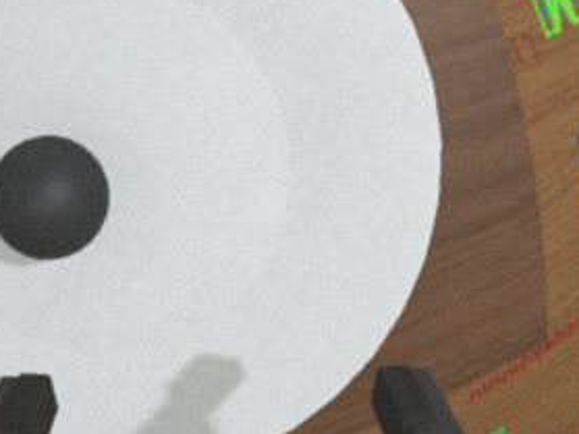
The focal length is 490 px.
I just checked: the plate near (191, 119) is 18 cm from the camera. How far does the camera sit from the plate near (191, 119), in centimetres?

Depth: 18 cm.

